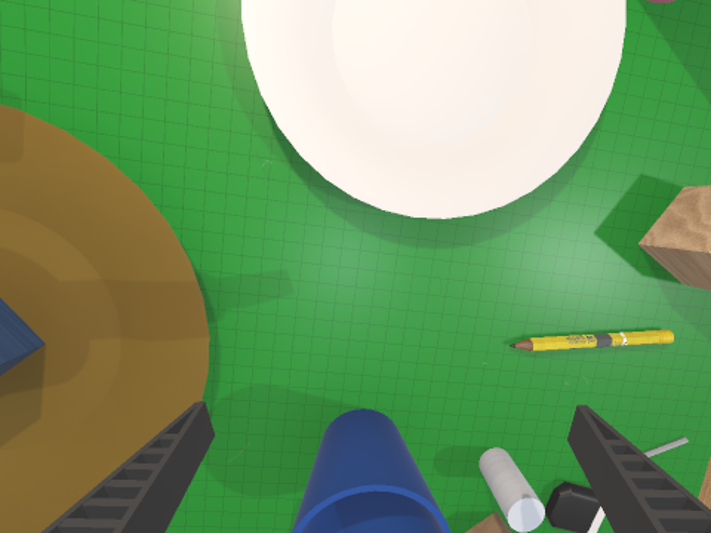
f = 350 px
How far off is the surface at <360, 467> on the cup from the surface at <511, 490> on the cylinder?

Roughly 10.3 centimeters.

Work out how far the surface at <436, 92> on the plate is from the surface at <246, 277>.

Straight line: 14.9 centimeters.

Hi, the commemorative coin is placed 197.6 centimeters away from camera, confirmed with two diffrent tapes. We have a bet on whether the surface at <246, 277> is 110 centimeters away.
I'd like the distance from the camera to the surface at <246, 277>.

Approximately 21 centimeters.

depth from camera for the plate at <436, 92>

Roughly 19.3 centimeters.

